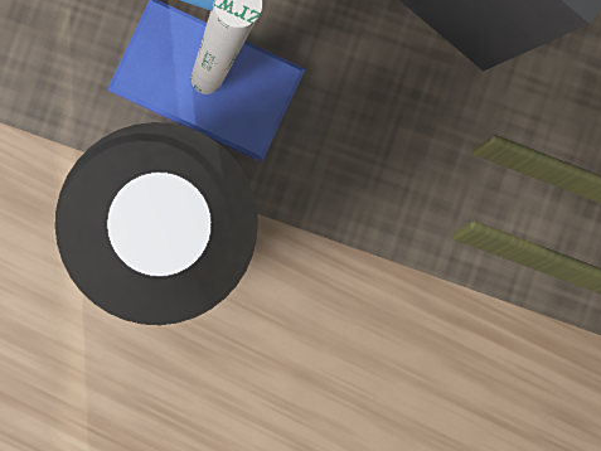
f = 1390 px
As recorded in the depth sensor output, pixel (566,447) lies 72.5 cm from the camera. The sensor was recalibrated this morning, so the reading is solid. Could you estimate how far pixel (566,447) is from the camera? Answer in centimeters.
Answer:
72.5
